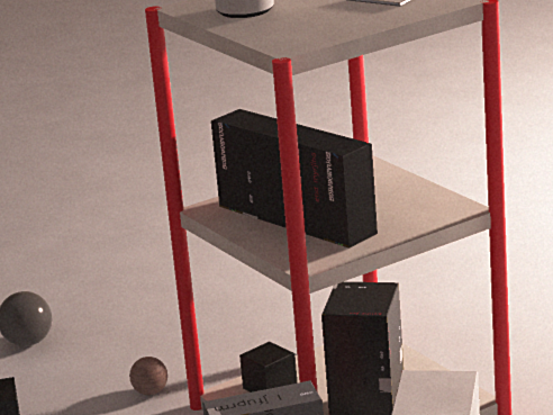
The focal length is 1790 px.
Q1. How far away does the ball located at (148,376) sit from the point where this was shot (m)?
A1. Maybe 1.84 m.

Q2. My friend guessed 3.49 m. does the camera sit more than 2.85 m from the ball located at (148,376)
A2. No

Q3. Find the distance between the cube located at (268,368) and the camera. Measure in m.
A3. The cube located at (268,368) sits about 1.78 m away.

